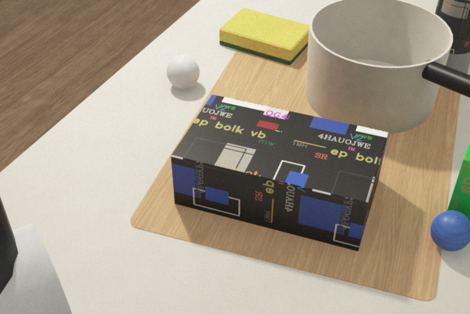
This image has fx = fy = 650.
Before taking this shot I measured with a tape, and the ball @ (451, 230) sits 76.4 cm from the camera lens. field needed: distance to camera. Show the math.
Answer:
Depth ≈ 76.4 cm, as given
So the depth is 76.4 cm.
